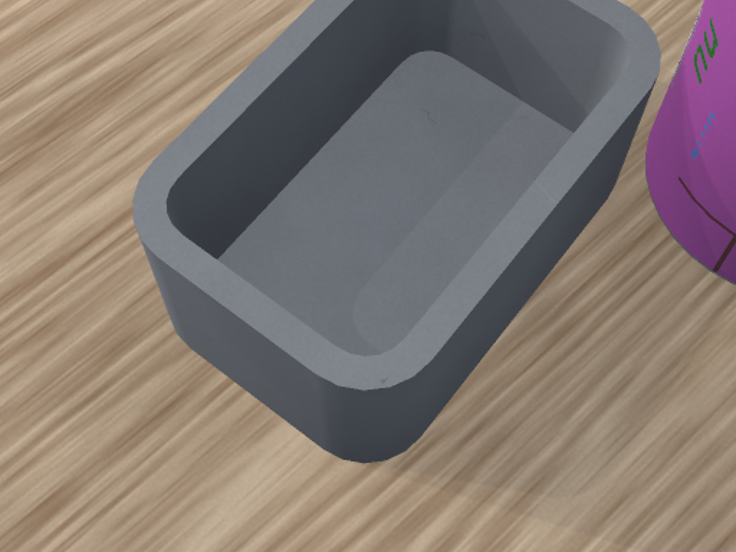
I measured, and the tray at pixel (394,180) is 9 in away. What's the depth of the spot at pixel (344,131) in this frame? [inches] 9.2
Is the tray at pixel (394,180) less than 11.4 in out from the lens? Yes.
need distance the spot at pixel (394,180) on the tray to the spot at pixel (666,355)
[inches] 2.5
